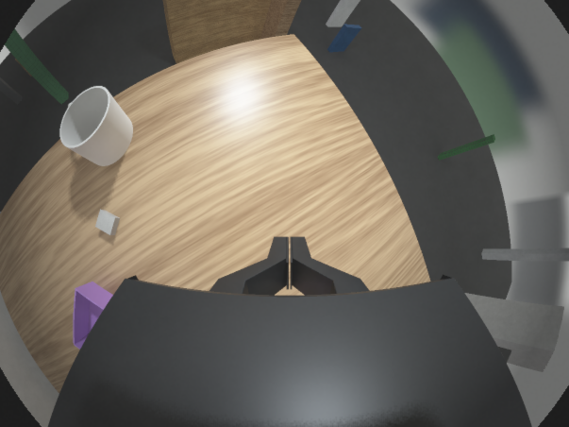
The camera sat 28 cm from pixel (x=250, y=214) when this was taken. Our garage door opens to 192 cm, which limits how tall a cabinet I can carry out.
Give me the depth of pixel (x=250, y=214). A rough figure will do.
28 cm
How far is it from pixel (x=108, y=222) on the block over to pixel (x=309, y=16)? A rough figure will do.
~235 cm
